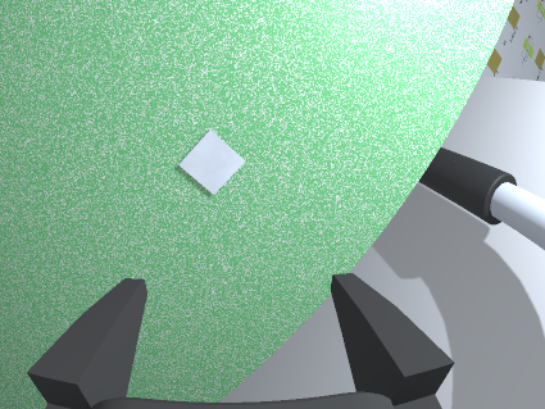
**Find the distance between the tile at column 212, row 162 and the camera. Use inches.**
14.1 inches

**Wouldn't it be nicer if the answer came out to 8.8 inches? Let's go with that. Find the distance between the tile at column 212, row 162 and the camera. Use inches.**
14.1 inches

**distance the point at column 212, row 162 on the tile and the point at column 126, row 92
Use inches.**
5 inches

